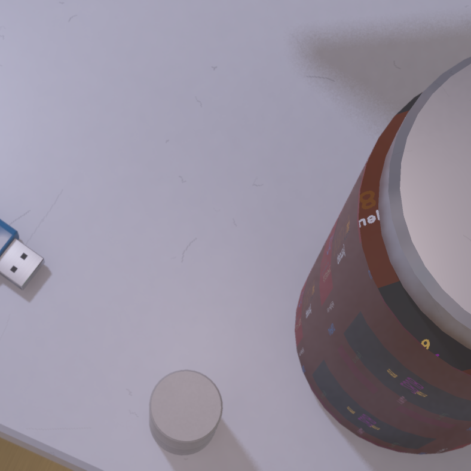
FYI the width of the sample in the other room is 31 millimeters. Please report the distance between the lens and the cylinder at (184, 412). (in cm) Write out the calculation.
True span ~ 2.1 cm
Edge pixels: (149, 412), (222, 412)
Span in pixels = 222 - 149 = 73 px
Focal length ~ 1180 px
Depth = focal length * true span / span in pixels = 1180 * 2.1 / 73 = 33.9 cm
